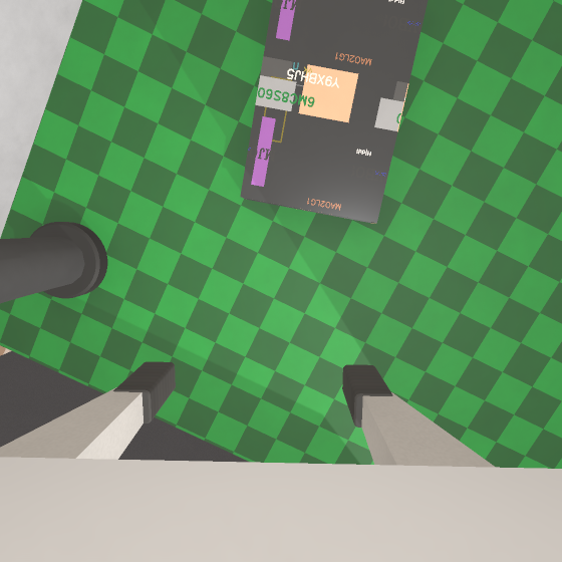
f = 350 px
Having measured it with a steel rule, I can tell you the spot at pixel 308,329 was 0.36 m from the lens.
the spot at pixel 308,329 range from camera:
0.36 m
